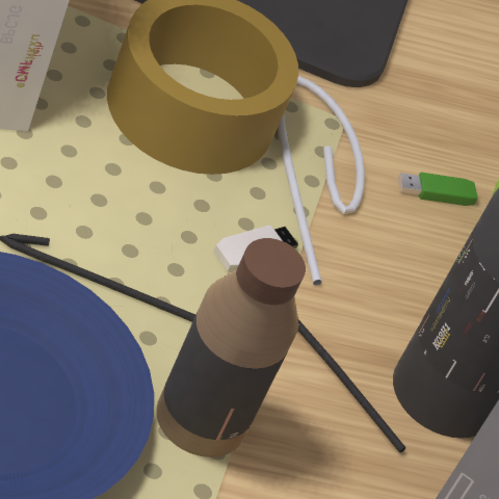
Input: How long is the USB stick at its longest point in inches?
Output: approx. 1.9 inches
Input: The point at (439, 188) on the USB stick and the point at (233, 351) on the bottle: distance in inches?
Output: approx. 10.8 inches
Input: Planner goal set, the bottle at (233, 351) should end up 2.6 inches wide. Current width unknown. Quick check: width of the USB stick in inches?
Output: approx. 0.7 inches
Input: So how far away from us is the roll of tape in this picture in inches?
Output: approx. 44.4 inches
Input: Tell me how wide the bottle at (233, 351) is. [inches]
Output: approx. 1.8 inches
